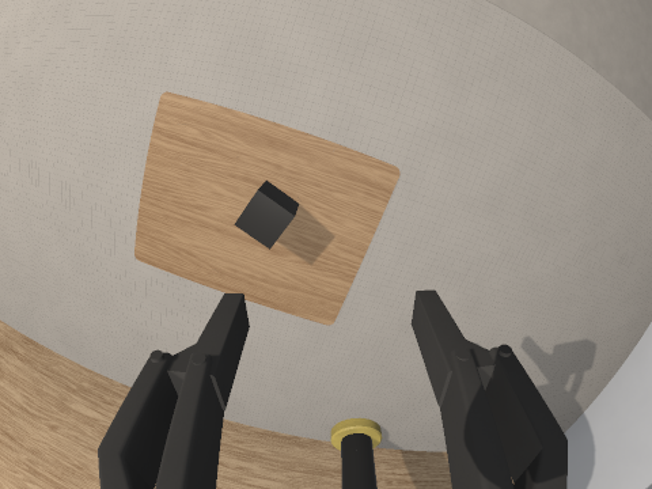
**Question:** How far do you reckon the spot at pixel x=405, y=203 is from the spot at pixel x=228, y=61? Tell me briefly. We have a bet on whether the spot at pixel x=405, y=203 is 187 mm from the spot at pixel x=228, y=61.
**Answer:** Straight line: 247 mm.

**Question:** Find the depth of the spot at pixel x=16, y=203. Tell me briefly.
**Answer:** 364 mm from the camera.

